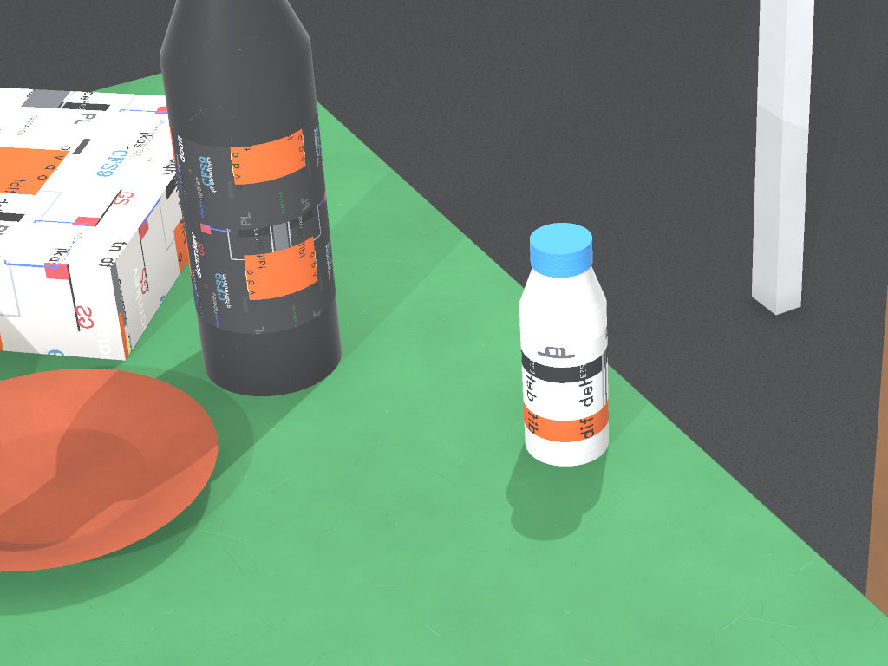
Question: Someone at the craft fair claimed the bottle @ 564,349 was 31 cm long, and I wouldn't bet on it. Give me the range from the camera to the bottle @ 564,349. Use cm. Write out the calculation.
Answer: Actual size: about 12.5 cm
Opposite edges: (561, 223), (566, 465)
Size in the image = sqrt((566 - 561)^2 + (465 - 223)^2) = 242 px
Focal length: about 2050 px
Depth = focal length * actual size / size in the image = 2050 * 12.5 / 242 = 105.9 cm
